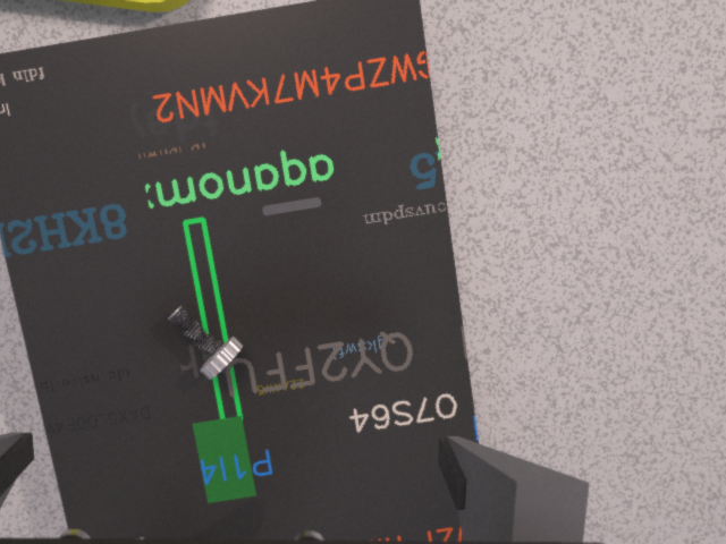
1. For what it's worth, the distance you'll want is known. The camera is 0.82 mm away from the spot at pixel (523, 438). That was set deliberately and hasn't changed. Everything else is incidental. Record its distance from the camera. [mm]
0.82 mm can't be right. It looks like about 226 mm.
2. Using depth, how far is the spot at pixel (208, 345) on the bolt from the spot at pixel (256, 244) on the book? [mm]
34 mm.
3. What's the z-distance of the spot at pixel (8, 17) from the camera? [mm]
192 mm.
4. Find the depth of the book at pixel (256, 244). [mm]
188 mm.
